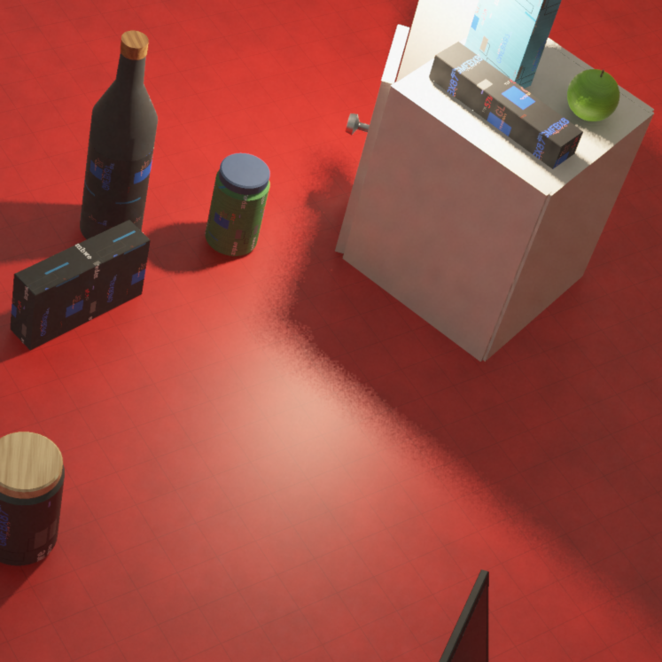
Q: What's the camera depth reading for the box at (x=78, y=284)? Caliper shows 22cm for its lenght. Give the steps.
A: Physical size ≈ 22.0 cm (from the question)
Opposite edges: (11, 317), (148, 249)
Size in pixels = √((148 − 11)² + (317 − 249)²) = 153 px
Focal length ≈ 1650 px
Distance from the camera = focal length × physical size / size in pixels = 1650 × 22.0 / 153 = 237.3 cm
